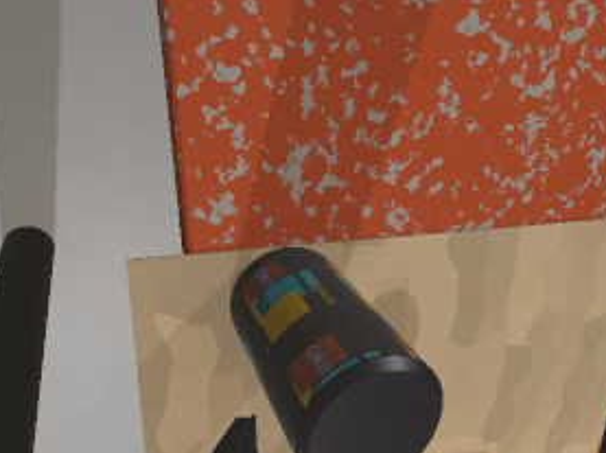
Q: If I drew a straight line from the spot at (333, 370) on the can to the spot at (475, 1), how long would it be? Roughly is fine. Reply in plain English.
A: 0.21 m or so.
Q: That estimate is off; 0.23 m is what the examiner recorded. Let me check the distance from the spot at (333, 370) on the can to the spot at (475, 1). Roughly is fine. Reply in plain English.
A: I'll go with the given 0.23 m.
